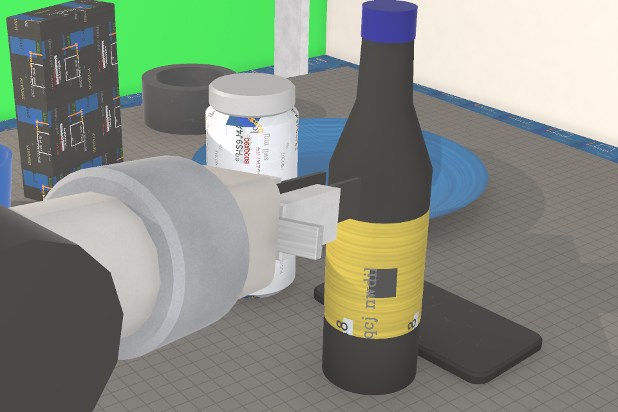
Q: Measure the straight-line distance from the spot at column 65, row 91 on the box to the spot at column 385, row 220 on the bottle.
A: 0.382 m
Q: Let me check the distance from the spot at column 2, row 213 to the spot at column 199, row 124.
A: 0.727 m
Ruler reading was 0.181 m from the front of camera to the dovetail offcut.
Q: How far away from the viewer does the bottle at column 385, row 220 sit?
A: 0.542 m
